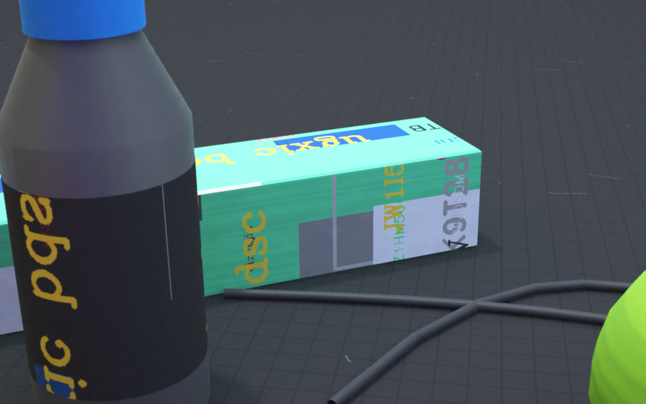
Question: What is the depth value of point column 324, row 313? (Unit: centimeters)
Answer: around 32.9 cm

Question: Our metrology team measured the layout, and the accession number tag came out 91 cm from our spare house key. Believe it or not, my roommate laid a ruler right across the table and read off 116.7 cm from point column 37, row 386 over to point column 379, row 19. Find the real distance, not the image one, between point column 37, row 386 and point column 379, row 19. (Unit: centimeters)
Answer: 116.7 cm

